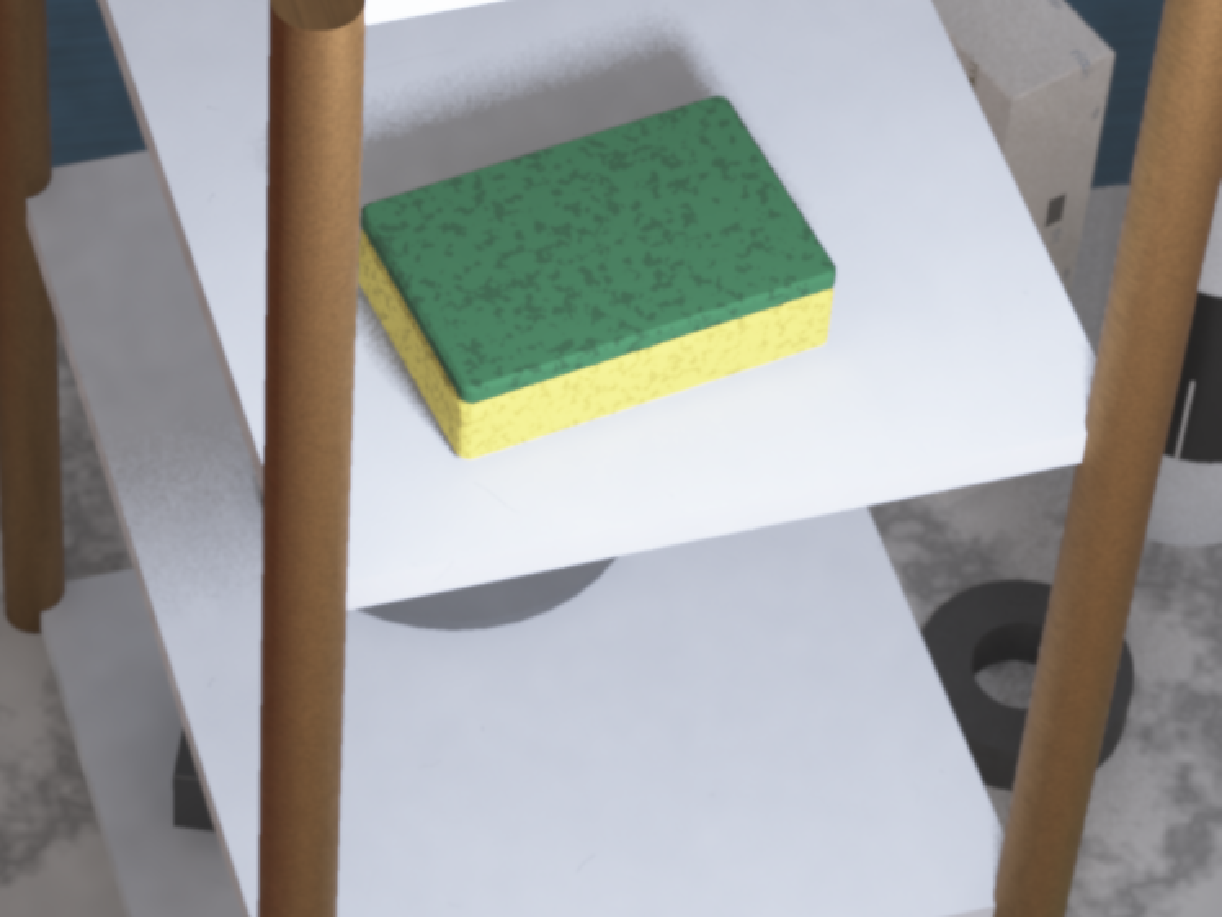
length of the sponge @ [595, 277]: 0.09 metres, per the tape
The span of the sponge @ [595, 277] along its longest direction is 0.09 metres.
